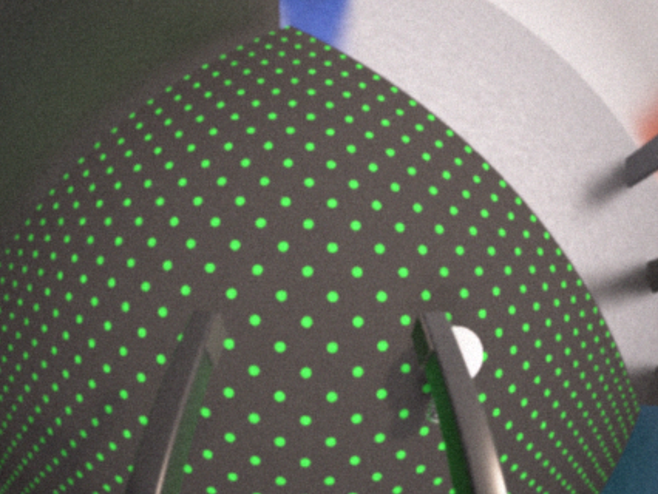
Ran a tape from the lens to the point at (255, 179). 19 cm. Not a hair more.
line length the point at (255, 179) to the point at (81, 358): 20 cm
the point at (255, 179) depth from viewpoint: 19 cm
